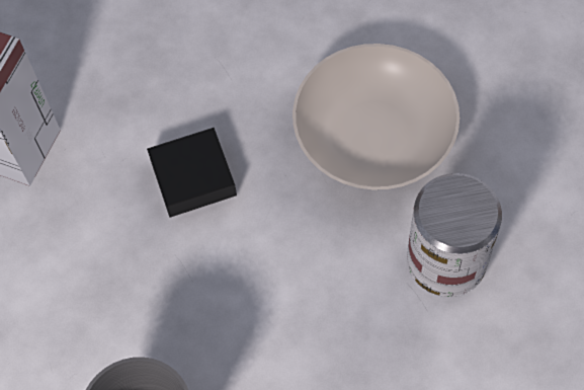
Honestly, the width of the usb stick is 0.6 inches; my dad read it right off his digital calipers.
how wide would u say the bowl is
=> 6.2 inches
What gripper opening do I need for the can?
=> 2.8 inches
